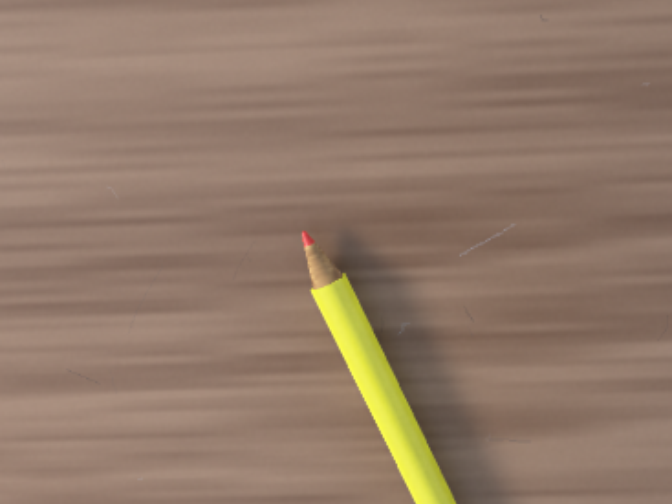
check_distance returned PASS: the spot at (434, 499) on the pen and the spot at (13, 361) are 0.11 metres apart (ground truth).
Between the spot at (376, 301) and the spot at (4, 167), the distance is 0.092 metres.
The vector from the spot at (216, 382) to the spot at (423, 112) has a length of 0.084 metres.
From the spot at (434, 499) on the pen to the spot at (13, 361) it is 0.11 metres.
